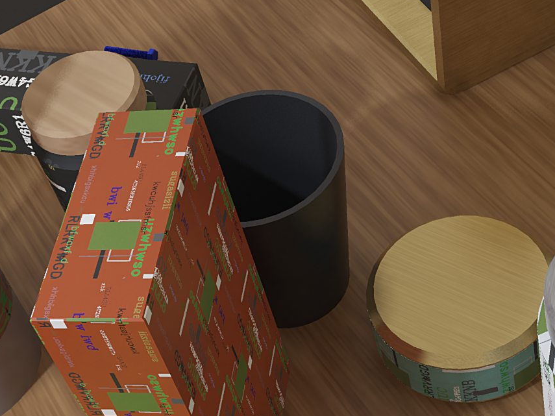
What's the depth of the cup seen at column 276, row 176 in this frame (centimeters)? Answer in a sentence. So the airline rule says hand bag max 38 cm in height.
The depth of the cup seen at column 276, row 176 is 60.7 cm.
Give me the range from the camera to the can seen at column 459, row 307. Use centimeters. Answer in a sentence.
Relative to the camera, the can seen at column 459, row 307 sits at a depth of 54.3 cm.
